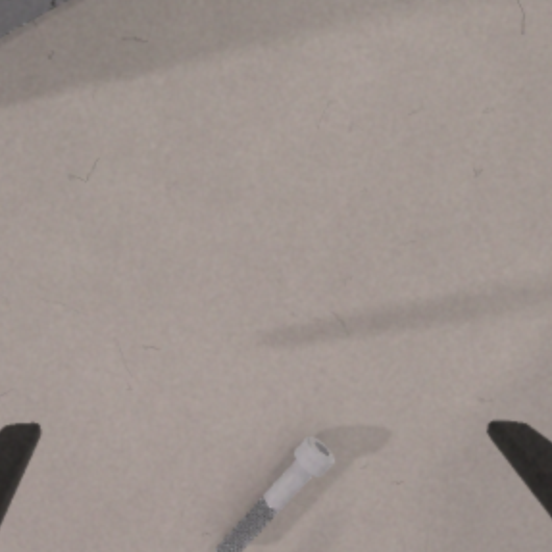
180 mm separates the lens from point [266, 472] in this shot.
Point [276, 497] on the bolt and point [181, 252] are 71 mm apart.
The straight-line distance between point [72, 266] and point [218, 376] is 48 mm.
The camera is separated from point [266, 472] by 180 mm.
